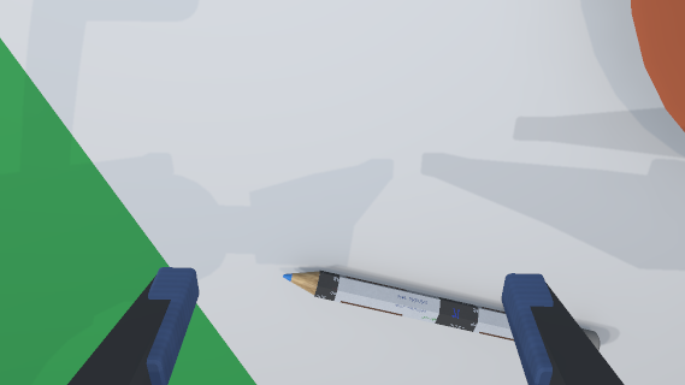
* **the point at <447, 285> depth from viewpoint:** 22 cm
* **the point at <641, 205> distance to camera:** 20 cm
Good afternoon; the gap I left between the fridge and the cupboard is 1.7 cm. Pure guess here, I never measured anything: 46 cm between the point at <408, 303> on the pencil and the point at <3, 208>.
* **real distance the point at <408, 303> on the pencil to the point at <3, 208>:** 16 cm
